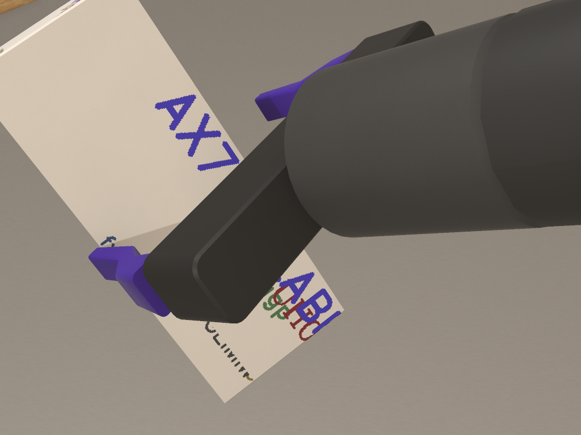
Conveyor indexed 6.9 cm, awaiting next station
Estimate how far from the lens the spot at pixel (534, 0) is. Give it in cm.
288.8 cm
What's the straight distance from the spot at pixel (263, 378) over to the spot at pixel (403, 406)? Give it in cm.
26.6 cm
